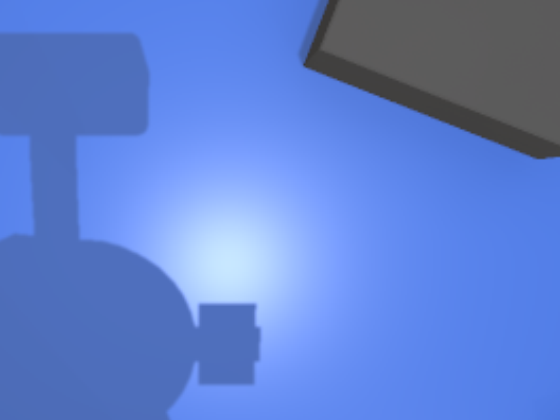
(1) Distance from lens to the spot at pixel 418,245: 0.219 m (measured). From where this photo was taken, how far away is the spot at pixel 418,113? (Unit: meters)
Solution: 0.218
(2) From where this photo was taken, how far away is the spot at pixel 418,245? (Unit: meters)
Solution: 0.219
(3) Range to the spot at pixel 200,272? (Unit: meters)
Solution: 0.202
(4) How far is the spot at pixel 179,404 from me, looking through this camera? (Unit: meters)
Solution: 0.2
